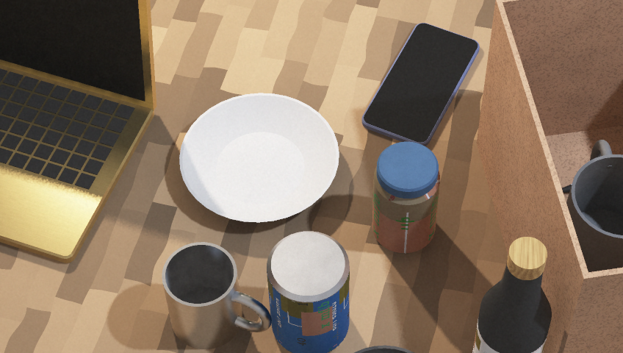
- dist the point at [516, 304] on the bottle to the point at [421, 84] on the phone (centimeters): 41
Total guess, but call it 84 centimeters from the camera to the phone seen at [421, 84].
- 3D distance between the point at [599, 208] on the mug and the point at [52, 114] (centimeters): 58
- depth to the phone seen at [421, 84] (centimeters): 144
